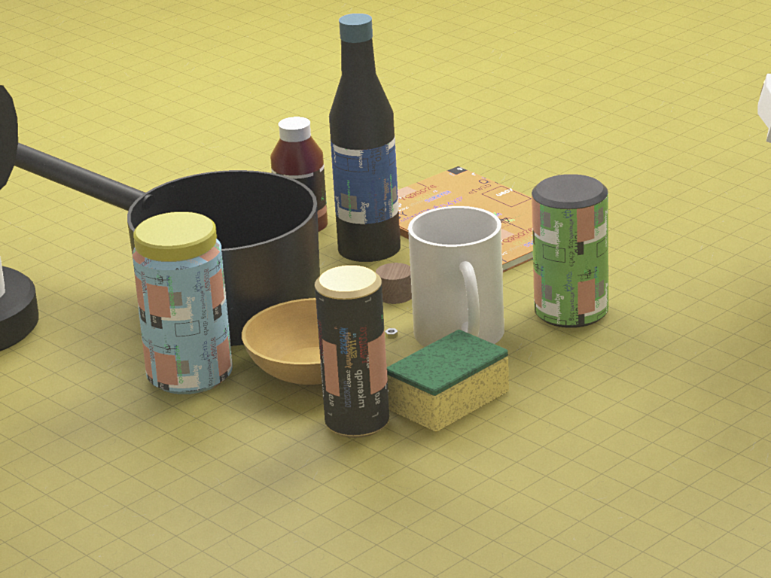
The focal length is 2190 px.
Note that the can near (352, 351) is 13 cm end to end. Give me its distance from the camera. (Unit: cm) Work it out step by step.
Real span = 13.0 cm (your figure)
Edge pixels: (346, 265), (359, 437)
Span in the image = √((359 - 346)² + (437 - 265)²) = 172 px
Depth = focal length × real span / span in the image = 2190 × 13.0 / 172 = 165.5 cm
